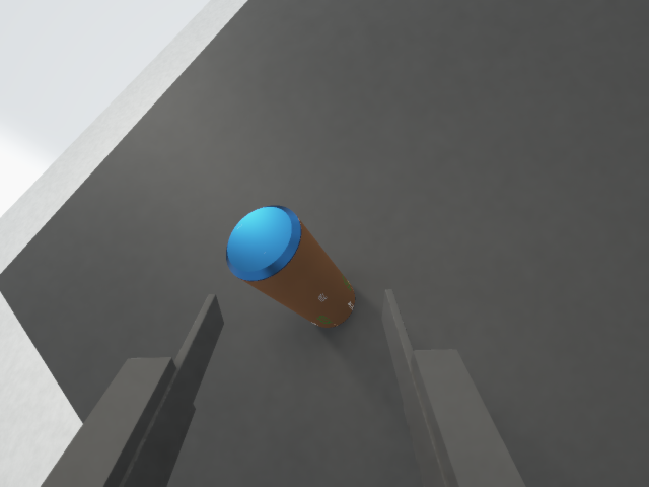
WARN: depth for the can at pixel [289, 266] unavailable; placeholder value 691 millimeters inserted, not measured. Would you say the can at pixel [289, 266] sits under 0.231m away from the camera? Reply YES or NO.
YES
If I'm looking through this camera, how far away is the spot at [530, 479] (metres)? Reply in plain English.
The range from the camera to the spot at [530, 479] is 0.175m.
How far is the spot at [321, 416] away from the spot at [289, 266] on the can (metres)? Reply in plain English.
Straight-line distance, the spot at [289, 266] on the can to the spot at [321, 416]: 0.152m.
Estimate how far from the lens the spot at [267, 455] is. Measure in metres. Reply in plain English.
The depth of the spot at [267, 455] is 0.234m.
